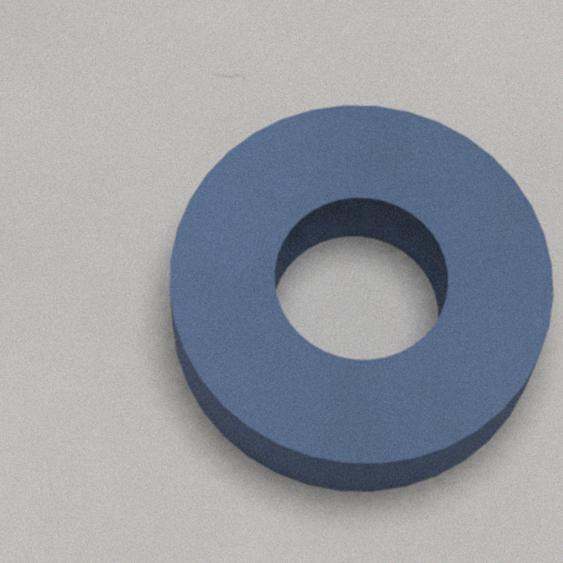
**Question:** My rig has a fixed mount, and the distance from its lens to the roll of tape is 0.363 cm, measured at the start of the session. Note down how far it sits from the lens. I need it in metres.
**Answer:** About 0.363 meters, going by the photo. Is 0.363 cm a typo?

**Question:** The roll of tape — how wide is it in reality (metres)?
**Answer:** About 0.07 meters.

